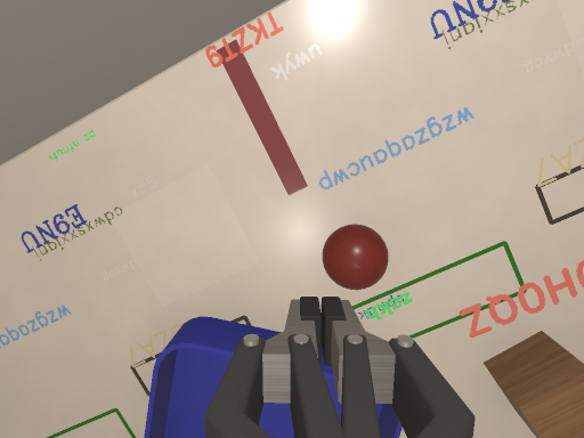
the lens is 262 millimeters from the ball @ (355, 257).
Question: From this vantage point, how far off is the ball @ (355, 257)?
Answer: 262 millimeters

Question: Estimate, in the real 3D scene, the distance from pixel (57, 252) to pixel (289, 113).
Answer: 252 millimeters

